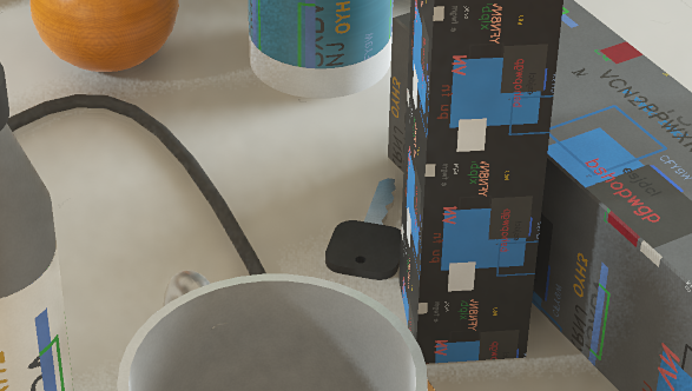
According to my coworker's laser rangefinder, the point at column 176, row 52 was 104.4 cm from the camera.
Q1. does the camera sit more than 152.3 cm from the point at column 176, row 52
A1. no

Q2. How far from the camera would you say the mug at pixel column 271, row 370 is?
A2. approximately 72 cm

